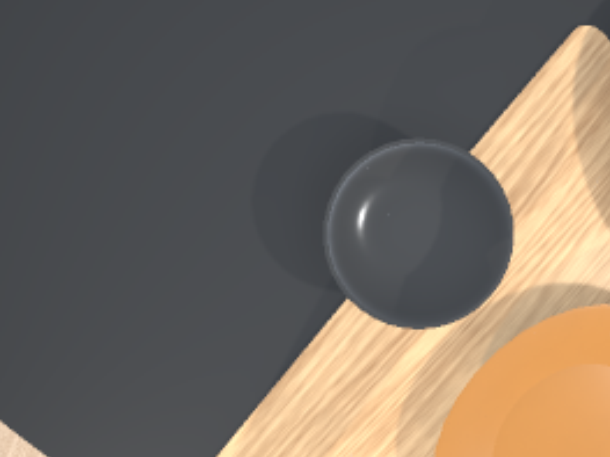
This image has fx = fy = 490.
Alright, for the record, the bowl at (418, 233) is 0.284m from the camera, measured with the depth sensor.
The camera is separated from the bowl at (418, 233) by 0.284m.
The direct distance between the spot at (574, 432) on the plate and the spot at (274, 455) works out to 0.217m.
